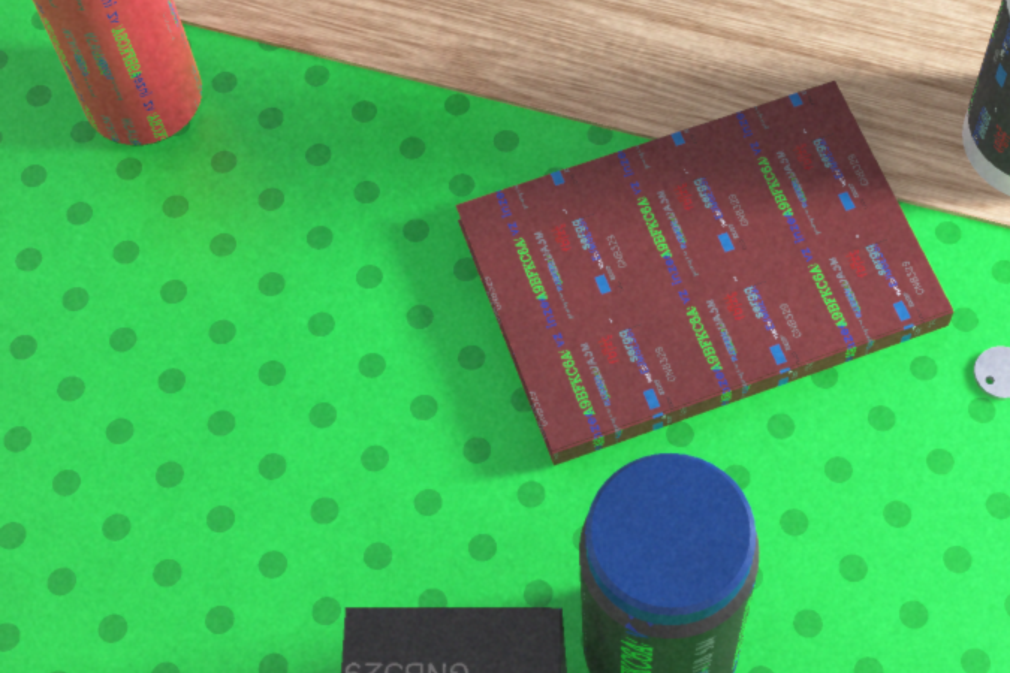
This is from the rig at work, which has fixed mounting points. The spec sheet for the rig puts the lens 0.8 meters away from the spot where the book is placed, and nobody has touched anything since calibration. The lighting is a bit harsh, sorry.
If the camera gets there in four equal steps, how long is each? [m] That would be 0.2 meters.
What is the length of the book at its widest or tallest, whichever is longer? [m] 0.178 meters end to end.
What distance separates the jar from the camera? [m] 0.617 meters.
